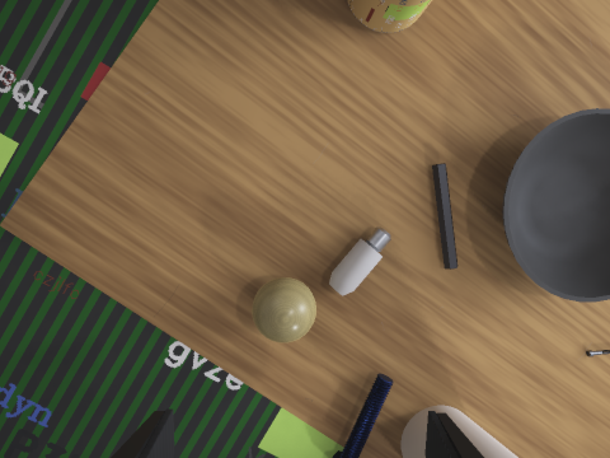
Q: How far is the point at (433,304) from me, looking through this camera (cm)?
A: Estimated at 28.5 cm.
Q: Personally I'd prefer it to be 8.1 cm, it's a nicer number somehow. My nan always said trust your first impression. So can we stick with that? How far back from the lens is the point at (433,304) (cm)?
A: Close to 28.5 cm.
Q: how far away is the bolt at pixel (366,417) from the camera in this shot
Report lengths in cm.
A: 27.5 cm from the camera.
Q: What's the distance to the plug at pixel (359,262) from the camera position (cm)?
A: Maybe 26 cm.
